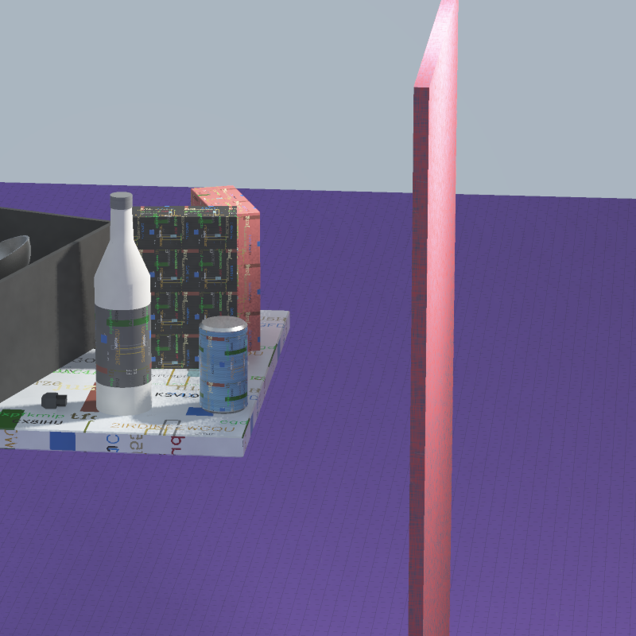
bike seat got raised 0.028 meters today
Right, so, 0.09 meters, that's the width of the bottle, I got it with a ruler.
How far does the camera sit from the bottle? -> around 5.82 meters
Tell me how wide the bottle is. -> 0.09 meters
